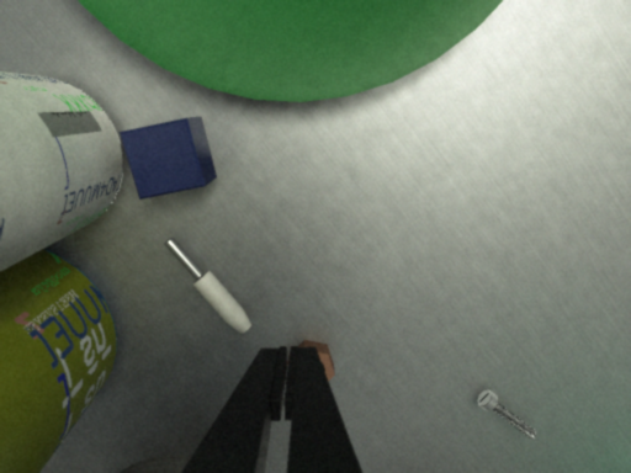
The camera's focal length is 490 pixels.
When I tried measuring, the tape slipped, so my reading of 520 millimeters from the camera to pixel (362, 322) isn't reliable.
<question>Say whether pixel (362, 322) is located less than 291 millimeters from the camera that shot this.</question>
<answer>yep</answer>
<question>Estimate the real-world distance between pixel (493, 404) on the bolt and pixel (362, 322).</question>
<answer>About 61 millimeters apart.</answer>
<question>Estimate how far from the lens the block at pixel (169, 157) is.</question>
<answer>About 150 millimeters.</answer>
